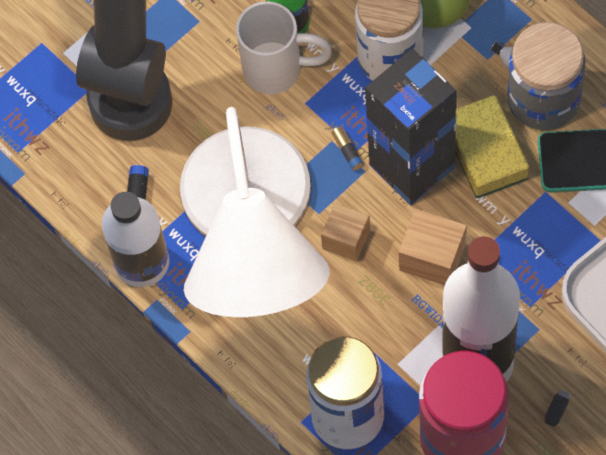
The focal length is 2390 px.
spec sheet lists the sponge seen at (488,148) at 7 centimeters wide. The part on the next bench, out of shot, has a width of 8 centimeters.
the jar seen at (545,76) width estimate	8 centimeters
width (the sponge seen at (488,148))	7 centimeters
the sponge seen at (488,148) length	10 centimeters
